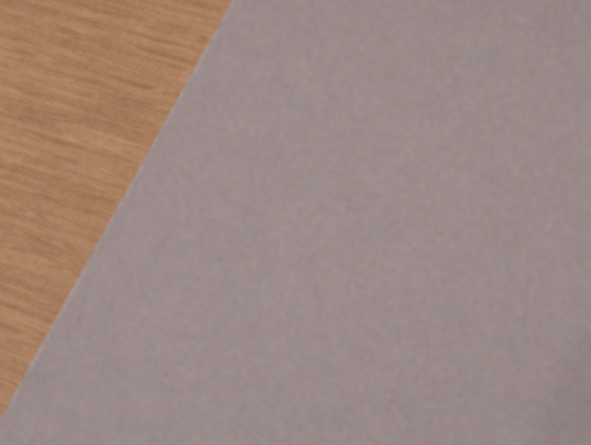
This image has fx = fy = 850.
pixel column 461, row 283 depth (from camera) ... 0.211 metres.
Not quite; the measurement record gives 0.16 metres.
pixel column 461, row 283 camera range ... 0.16 metres.
